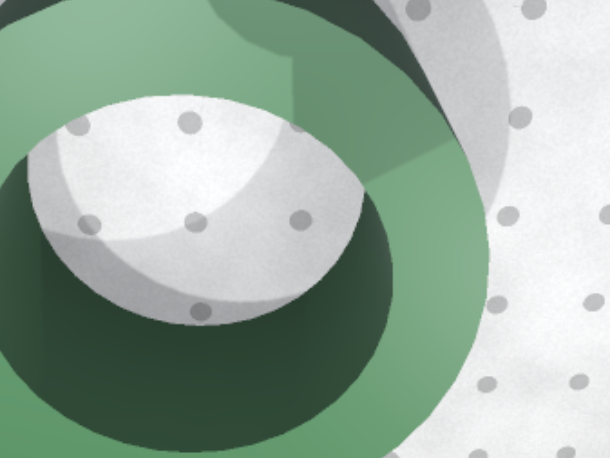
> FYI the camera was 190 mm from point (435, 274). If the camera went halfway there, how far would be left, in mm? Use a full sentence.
Going by the figure you gave, it's 95 mm.
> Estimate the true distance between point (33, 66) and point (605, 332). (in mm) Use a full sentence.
The straight-line distance between point (33, 66) and point (605, 332) is 166 mm.
